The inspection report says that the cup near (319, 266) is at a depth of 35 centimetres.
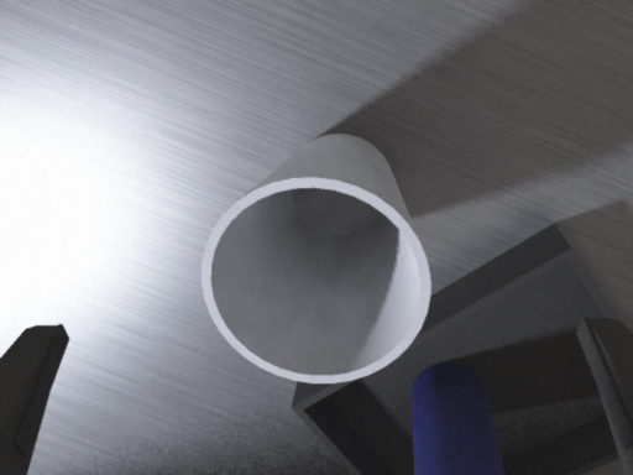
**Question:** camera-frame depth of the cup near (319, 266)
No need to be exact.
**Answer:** 35 centimetres

